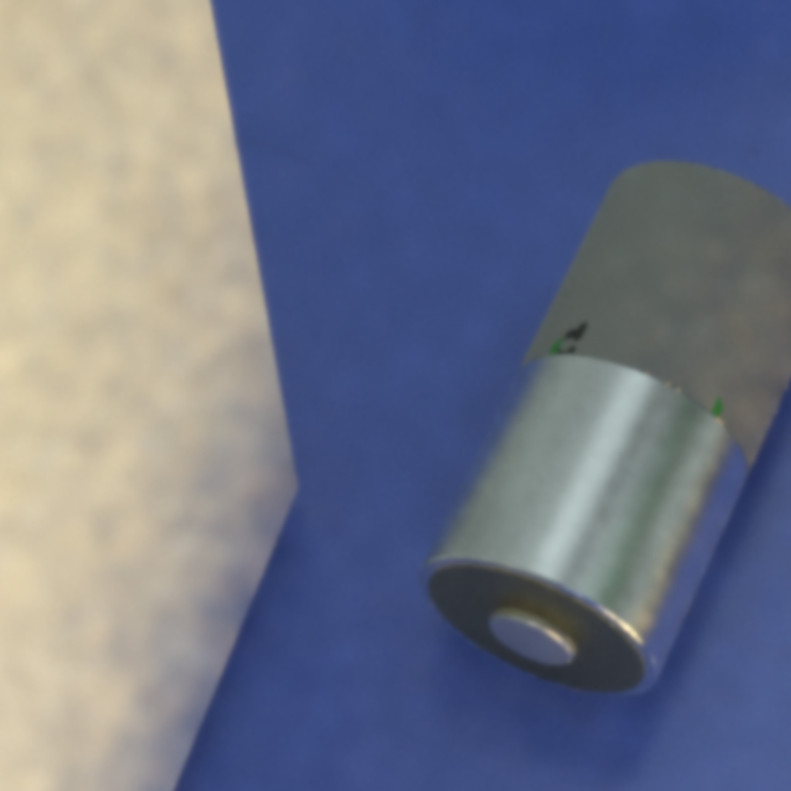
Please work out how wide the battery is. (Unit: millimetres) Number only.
25

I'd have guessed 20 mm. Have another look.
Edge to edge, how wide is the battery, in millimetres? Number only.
25

